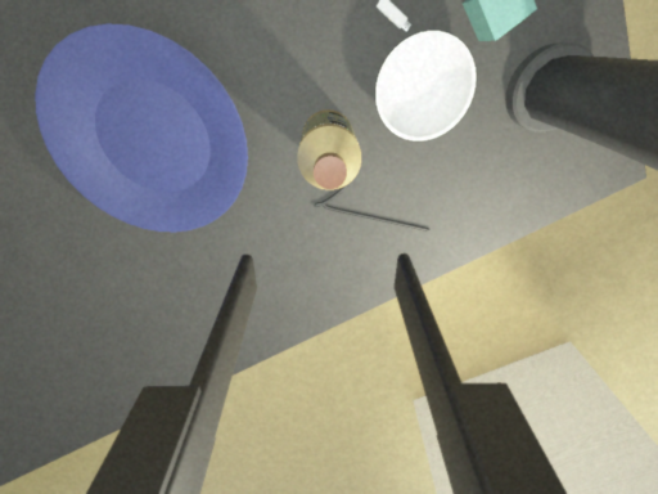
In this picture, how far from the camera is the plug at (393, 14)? About 332 mm from the camera.
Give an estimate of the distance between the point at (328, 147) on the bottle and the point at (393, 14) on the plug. My estimate is 164 mm.
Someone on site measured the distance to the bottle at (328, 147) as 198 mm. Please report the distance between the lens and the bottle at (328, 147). It's 198 mm away.
